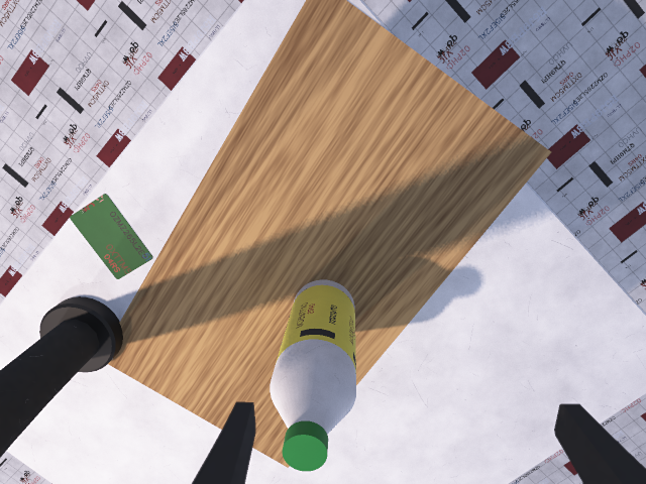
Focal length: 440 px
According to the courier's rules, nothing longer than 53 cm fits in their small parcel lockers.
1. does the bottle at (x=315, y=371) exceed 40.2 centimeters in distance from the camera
no
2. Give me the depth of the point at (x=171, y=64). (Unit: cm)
It's about 104.7 centimeters away.
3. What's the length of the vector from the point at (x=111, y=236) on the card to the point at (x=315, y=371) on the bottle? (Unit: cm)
My estimate is 29.5 centimeters.
